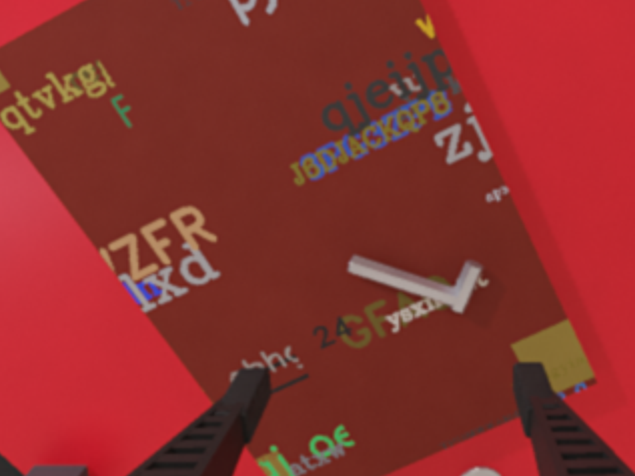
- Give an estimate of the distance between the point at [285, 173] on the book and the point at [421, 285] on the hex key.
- 2.4in.
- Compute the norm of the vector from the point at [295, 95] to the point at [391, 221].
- 2.1in.
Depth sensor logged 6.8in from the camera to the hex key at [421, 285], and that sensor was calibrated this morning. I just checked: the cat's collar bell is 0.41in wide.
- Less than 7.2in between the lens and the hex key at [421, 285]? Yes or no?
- Yes.
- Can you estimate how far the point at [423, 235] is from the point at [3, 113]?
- 5.2in.
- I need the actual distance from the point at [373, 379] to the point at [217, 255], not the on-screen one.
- 2.8in.
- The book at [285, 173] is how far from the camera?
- 6.8in.
